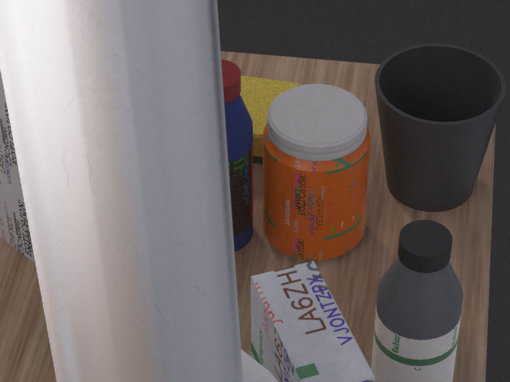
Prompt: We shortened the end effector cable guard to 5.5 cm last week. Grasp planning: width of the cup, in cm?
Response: approx. 8 centimetres

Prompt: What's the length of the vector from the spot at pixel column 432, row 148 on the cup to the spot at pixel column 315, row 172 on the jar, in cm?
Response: approx. 9.4 centimetres

